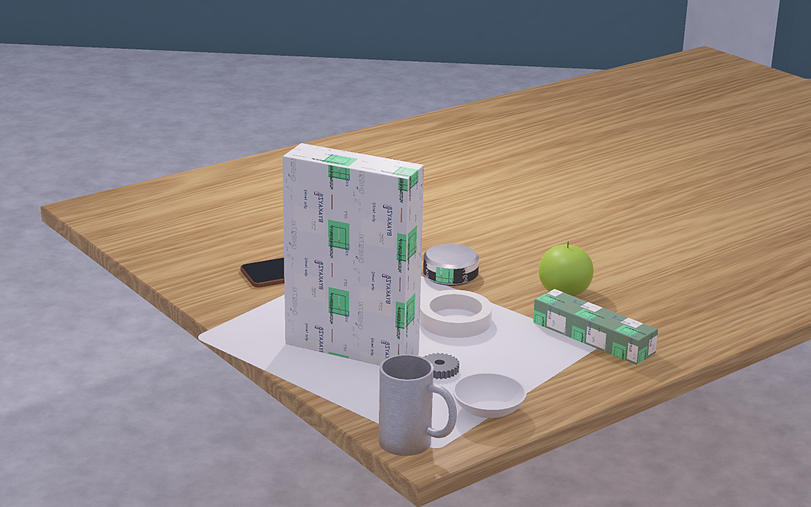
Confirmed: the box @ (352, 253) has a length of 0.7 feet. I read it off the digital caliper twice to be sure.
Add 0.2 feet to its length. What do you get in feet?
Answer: 0.9 feet
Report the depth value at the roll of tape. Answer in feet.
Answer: About 5.1 feet
